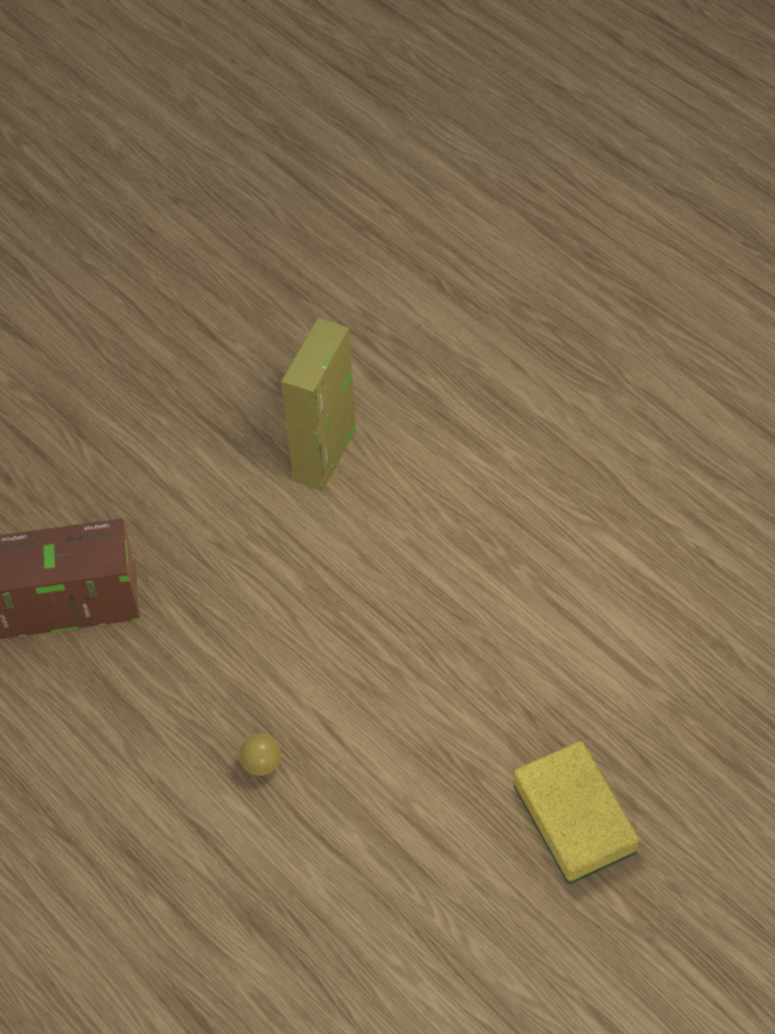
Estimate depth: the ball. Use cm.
163 centimeters
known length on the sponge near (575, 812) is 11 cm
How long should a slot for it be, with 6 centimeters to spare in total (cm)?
17 centimeters
